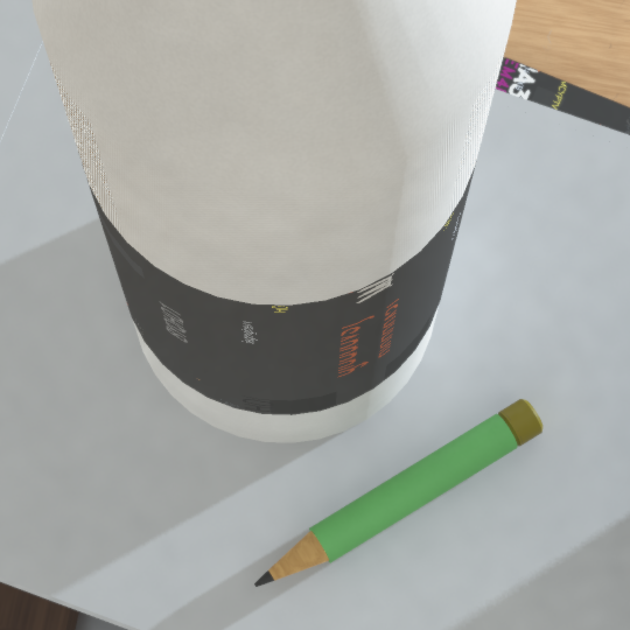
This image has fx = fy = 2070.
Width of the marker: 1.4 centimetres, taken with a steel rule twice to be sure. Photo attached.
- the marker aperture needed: 1.4 centimetres
